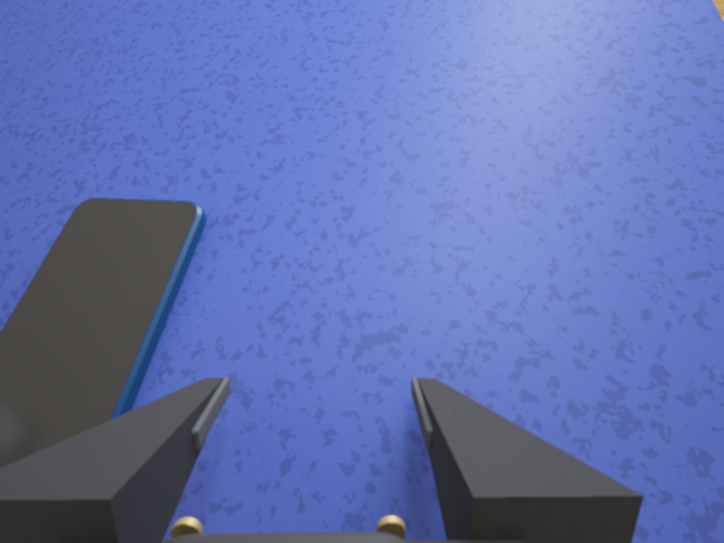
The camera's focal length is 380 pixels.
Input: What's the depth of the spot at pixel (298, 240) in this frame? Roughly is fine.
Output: 18 cm
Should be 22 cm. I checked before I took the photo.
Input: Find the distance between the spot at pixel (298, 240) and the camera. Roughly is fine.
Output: 22 cm
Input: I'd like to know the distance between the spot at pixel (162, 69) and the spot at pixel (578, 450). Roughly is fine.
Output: 40 cm
